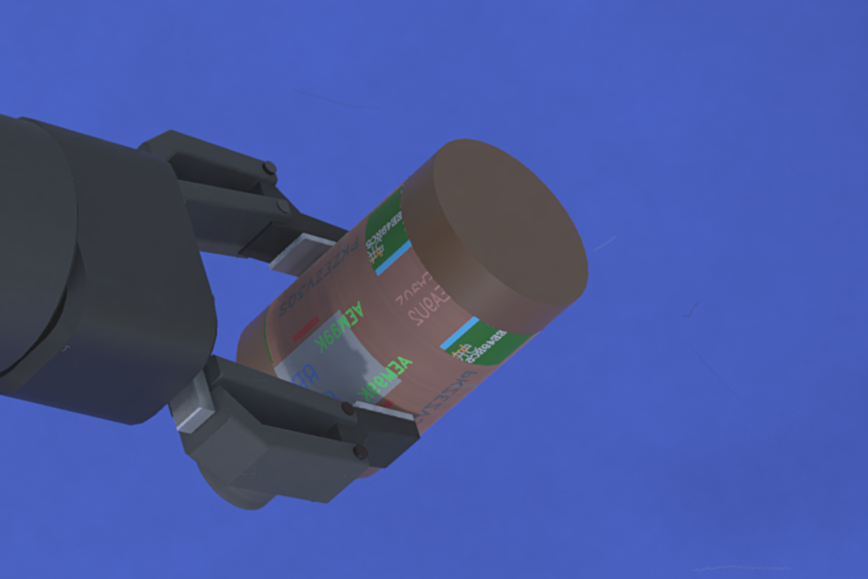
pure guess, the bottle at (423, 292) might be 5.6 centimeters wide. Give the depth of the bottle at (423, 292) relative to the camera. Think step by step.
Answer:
Actual size ≈ 5.9 cm
Edges: (351, 230), (485, 378)
Apparent size = sqrt((485 - 351)^2 + (378 - 230)^2) = 200 px
Focal length ≈ 4150 px
Distance = focal length * actual size / apparent size = 4150 * 5.9 / 200 = 122.4 cm
